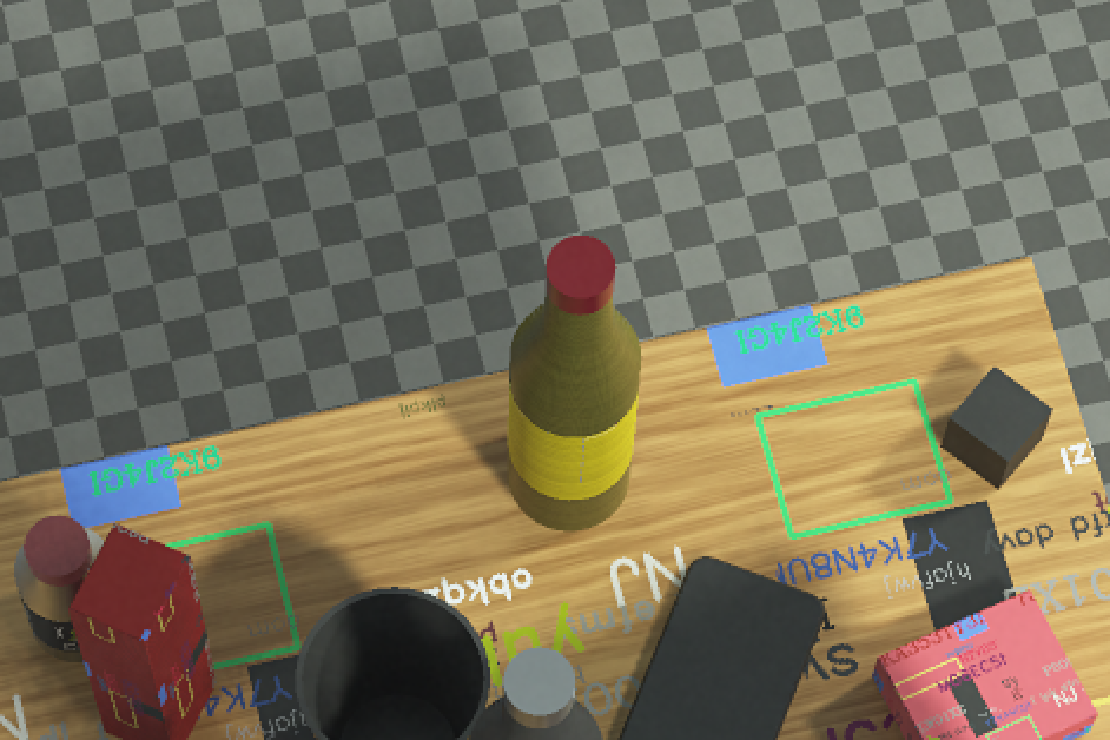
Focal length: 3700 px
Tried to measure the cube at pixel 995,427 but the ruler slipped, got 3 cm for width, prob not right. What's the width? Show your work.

Distance ≈ 178.3 cm
Endpoints: (963, 403), (1029, 452)
Size in the image = √((1029 − 963)² + (452 − 403)²) = 82 px
Real size = distance × size in the image ÷ focal length = 178.3 × 82 ÷ 3700 = 4.0 cm
